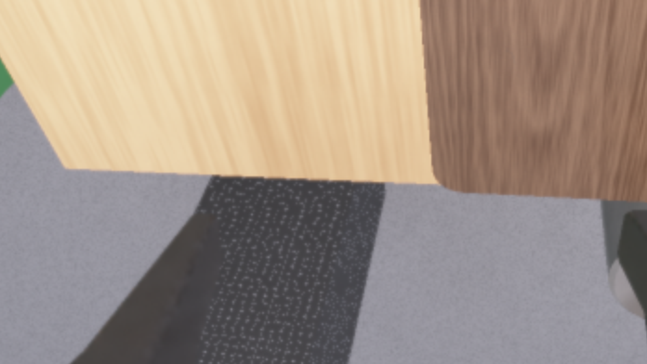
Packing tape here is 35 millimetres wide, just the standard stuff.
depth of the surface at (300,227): 1365 millimetres
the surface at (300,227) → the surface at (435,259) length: 672 millimetres
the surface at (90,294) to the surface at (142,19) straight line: 2330 millimetres
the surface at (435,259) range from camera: 1913 millimetres
